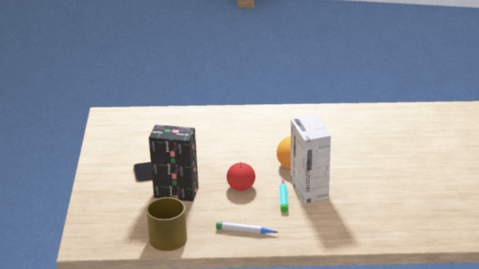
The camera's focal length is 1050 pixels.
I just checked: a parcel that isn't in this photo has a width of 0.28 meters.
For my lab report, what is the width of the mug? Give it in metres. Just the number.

0.08

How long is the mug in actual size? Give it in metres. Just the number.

0.12

